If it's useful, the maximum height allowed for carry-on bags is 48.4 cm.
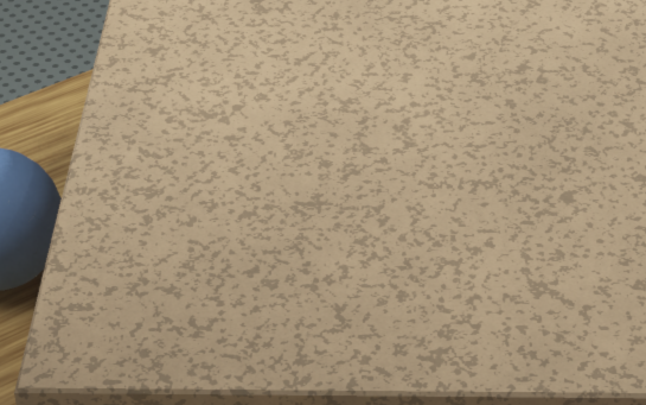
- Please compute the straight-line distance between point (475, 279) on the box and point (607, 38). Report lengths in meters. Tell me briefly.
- Approximately 0.115 metres.
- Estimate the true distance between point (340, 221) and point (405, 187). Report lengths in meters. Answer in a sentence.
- It comes to 0.022 metres.
